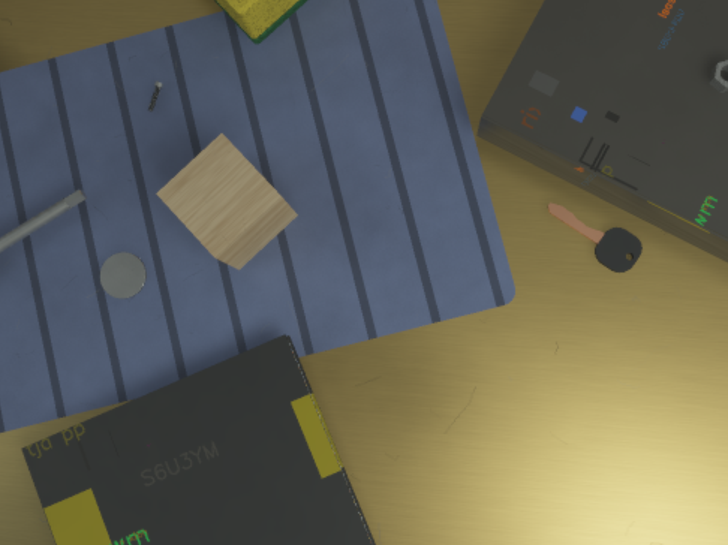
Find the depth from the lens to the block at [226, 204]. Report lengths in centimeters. 33.6 cm
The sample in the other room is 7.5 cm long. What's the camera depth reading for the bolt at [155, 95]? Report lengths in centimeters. 39 cm
